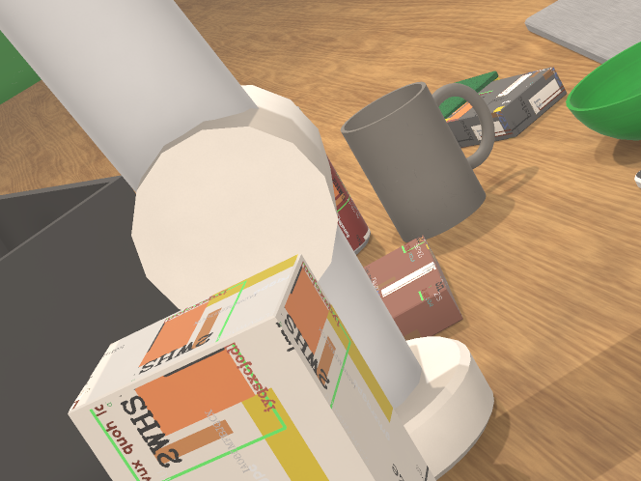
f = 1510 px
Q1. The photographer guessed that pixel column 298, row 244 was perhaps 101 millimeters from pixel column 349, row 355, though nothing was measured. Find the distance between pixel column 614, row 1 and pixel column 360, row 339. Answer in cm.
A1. Taking depth into account, pixel column 614, row 1 and pixel column 360, row 339 are 75 centimeters apart.

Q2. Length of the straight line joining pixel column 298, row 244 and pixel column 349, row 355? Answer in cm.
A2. Going straight from pixel column 298, row 244 to pixel column 349, row 355 covers 10.8 centimeters.

